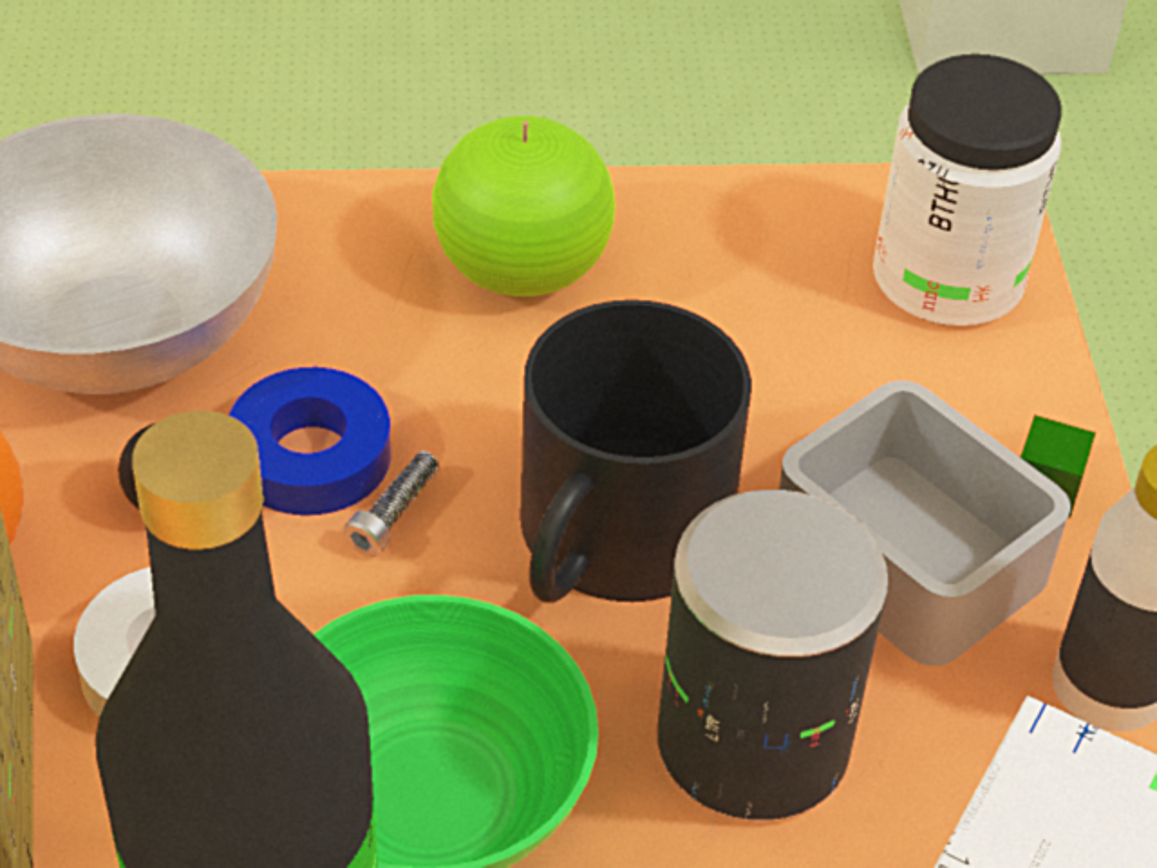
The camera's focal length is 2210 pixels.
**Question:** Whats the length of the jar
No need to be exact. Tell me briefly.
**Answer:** The true length of the jar, not its pixel size, is 12 cm.

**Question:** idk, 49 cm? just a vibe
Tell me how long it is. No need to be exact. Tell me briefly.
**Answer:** Along its longest axis, the jar measures 12 cm.

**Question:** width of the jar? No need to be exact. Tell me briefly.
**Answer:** Measured across, the jar comes to 7 cm.

